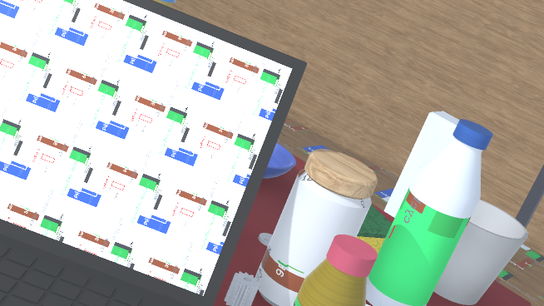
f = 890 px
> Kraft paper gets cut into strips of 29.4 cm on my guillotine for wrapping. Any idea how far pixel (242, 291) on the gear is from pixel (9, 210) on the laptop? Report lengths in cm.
about 17.7 cm
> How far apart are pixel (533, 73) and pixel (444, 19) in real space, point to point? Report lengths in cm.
about 41.2 cm
